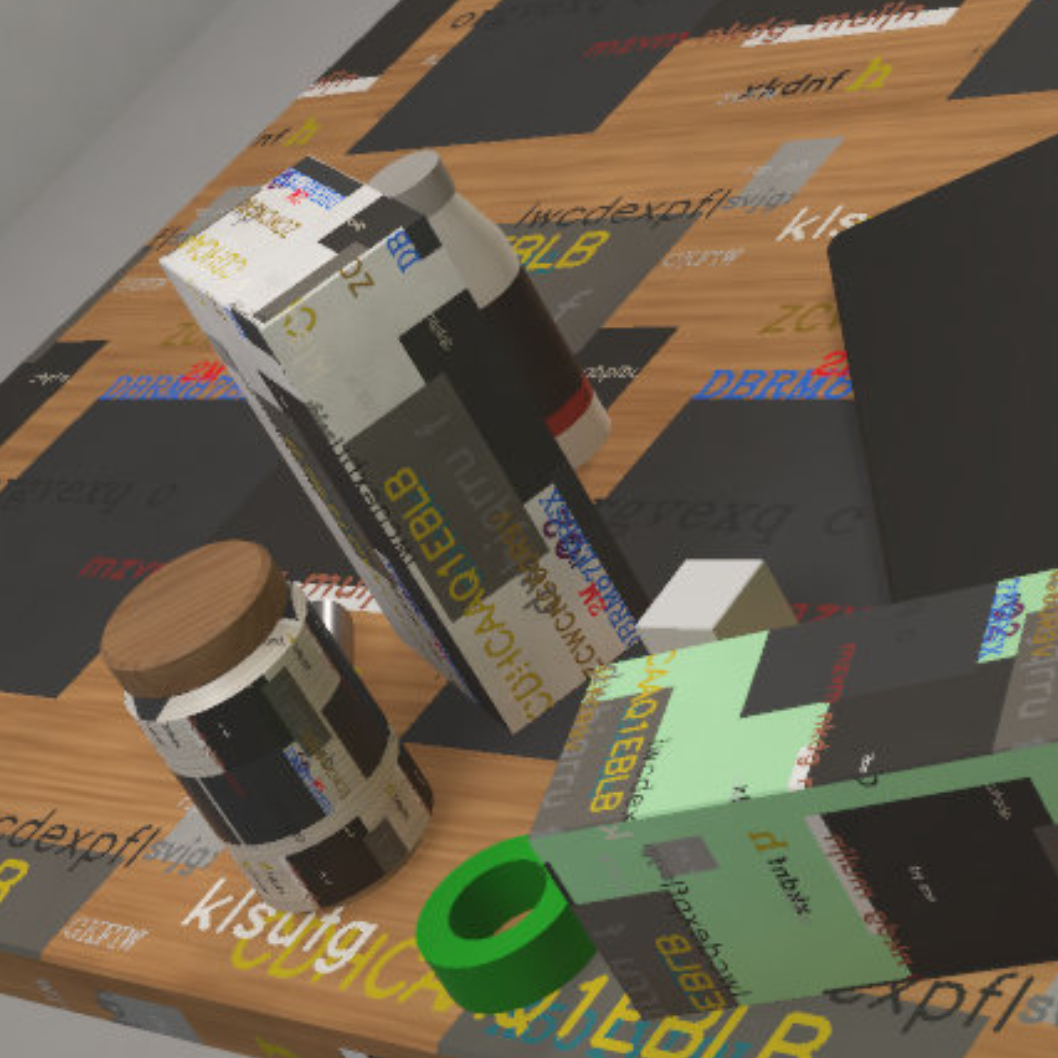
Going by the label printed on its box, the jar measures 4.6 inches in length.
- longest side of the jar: 4.6 inches
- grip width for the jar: 2.4 inches
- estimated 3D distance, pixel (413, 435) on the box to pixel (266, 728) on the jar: 4 inches
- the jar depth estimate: 35.4 inches
